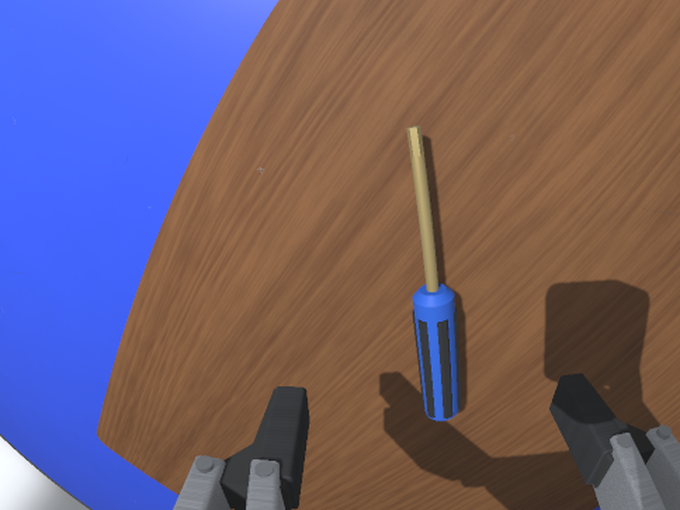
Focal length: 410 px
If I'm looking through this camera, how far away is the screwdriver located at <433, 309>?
14.7cm
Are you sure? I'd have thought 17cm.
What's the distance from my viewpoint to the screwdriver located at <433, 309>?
14.7cm
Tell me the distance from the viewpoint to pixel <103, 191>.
17.7cm
